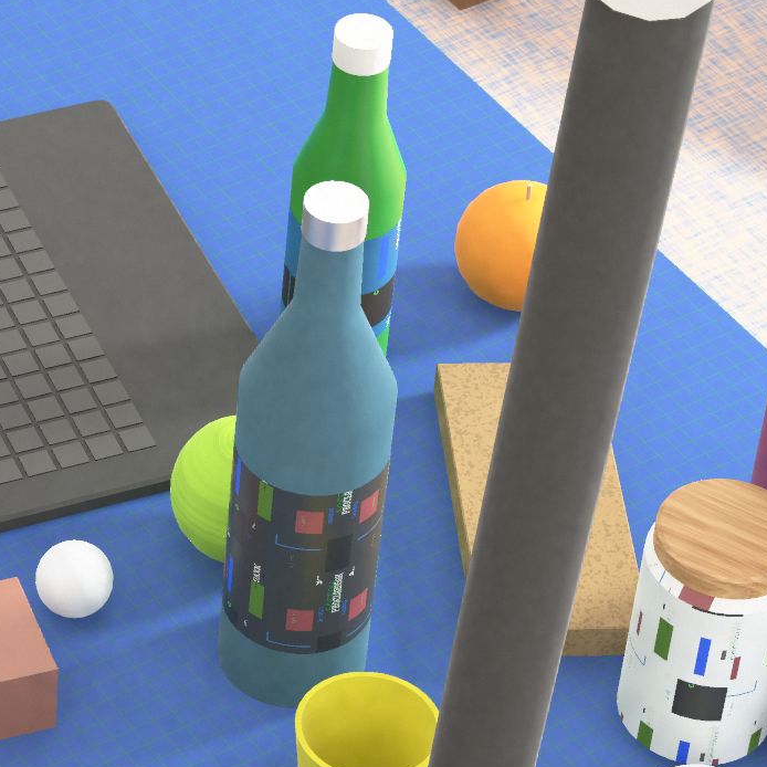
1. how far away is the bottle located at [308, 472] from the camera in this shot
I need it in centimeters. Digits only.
183
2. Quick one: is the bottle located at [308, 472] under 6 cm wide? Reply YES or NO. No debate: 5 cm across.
YES
